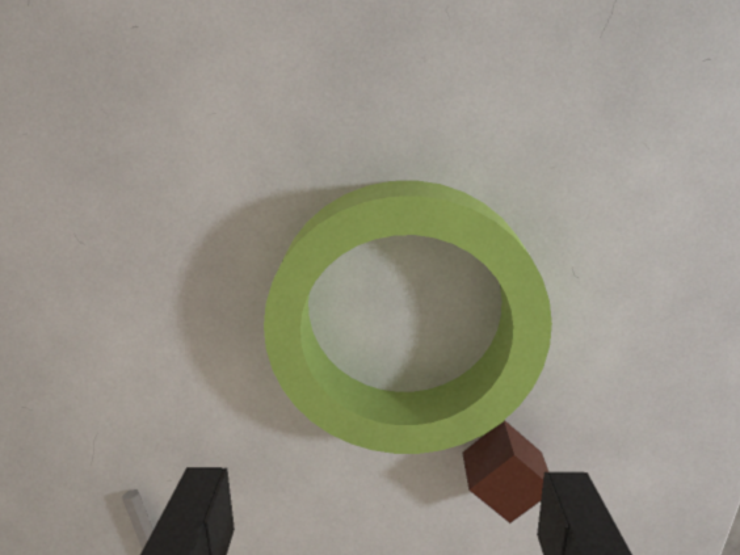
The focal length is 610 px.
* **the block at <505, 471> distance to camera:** 239mm
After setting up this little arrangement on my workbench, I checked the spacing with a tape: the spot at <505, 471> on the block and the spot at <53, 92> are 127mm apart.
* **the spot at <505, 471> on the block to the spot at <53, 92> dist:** 127mm
